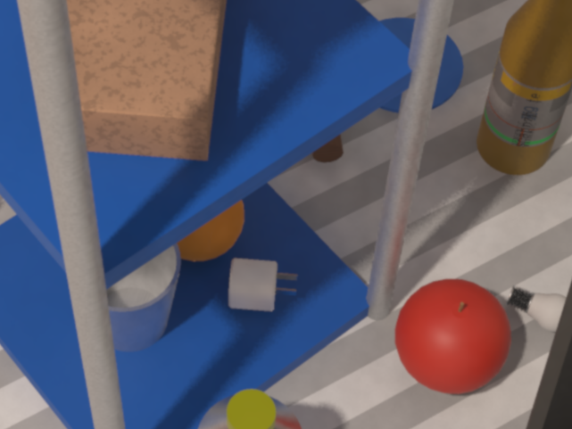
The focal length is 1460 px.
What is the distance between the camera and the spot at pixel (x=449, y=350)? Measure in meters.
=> I'd estimate 1.007 metres.
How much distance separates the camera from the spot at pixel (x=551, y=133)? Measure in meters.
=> 1.131 metres or so.
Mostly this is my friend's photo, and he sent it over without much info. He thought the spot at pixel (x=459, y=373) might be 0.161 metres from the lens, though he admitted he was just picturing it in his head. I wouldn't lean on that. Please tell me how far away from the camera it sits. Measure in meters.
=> Roughly 1.012 metres from the viewpoint.
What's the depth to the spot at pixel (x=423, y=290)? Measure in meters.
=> Around 1.037 metres.
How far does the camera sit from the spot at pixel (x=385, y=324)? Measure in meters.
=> About 1.092 metres from the camera.
